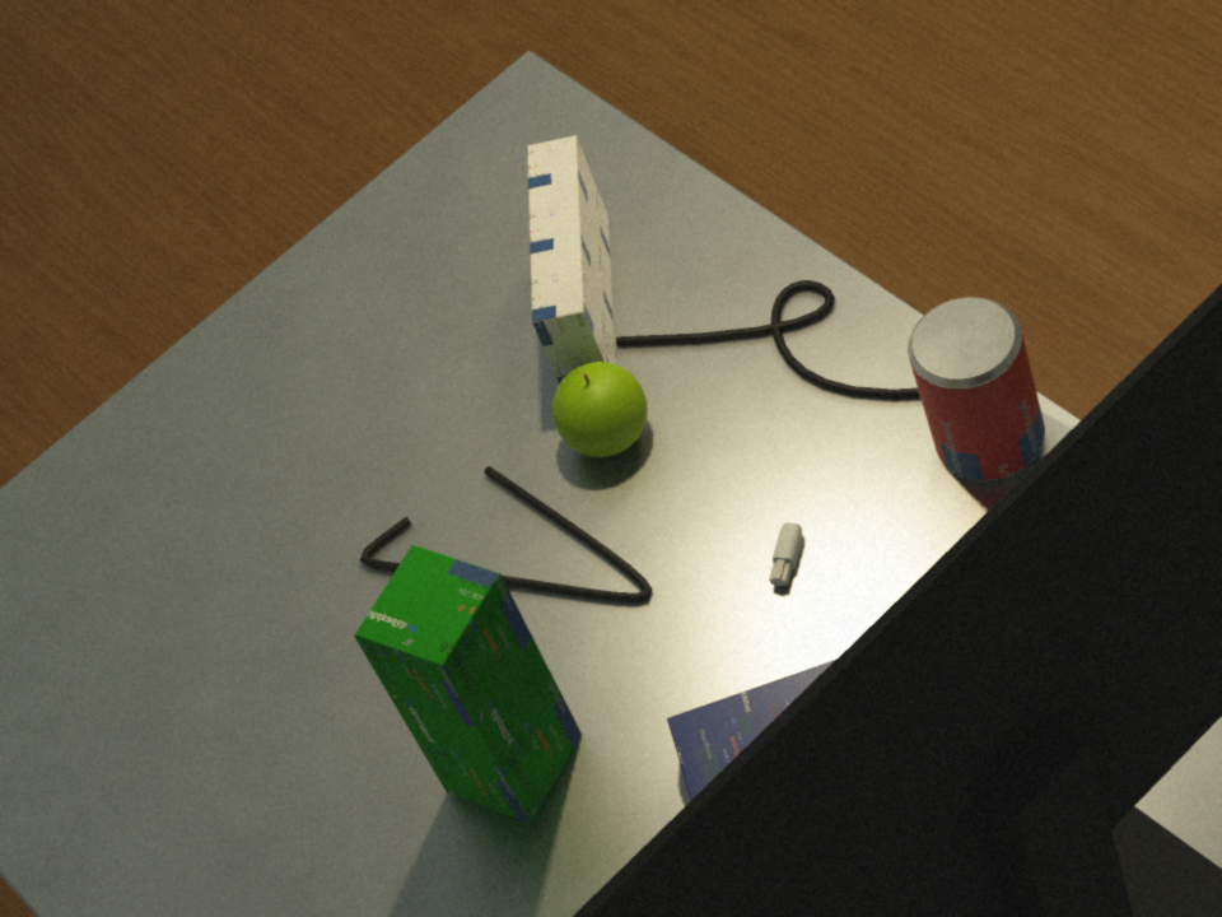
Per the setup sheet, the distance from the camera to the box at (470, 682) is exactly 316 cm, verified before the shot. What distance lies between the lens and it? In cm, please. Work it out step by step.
Depth = 316.0 cm, as given
No estimate is needed, so the answer is 316.0 cm.
